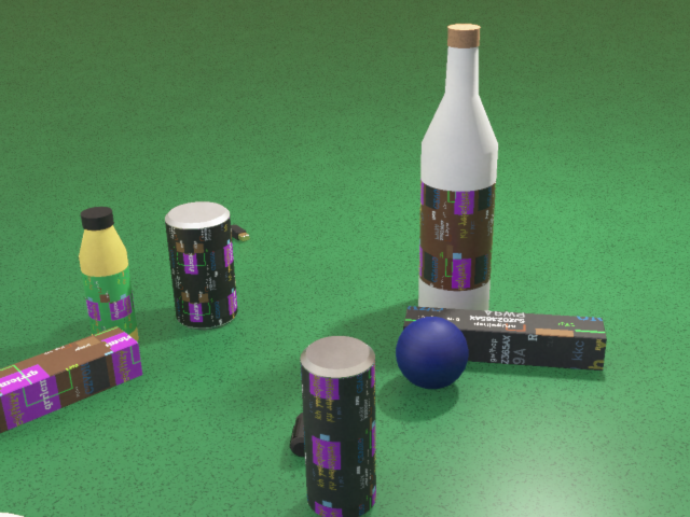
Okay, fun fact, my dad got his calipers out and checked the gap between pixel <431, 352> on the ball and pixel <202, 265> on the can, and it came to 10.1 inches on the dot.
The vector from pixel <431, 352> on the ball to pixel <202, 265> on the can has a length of 10.1 inches.
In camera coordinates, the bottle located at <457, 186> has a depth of 33.1 inches.
